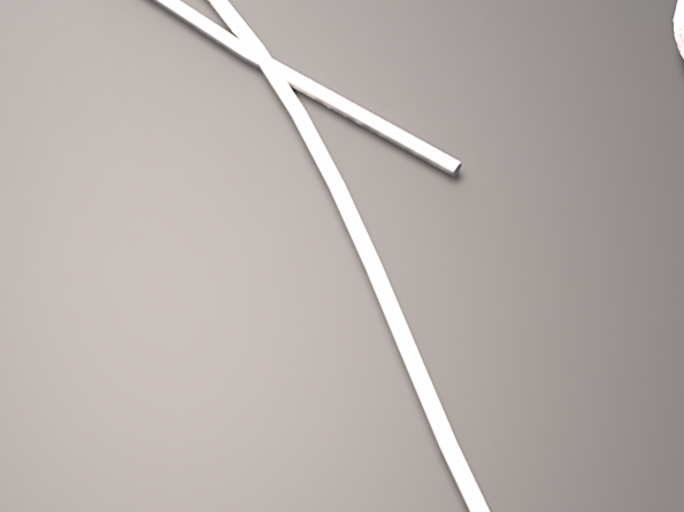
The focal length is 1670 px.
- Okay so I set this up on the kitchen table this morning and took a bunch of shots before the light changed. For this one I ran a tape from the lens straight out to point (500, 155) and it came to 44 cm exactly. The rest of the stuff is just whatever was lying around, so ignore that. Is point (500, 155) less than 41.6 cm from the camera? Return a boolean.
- false
